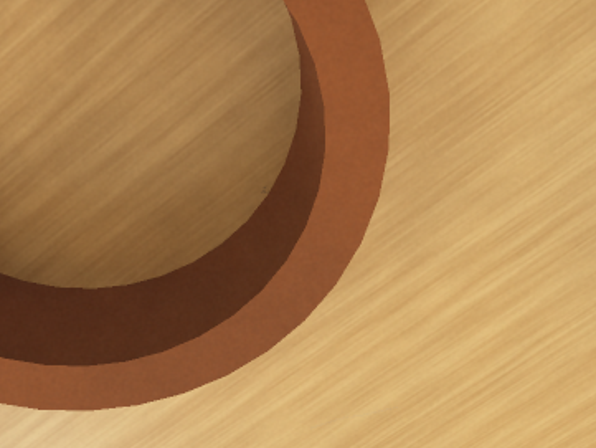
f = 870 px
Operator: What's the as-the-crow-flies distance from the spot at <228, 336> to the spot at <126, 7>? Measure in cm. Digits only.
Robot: 5.6
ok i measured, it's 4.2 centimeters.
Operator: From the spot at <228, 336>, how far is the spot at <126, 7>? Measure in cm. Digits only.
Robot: 4.2
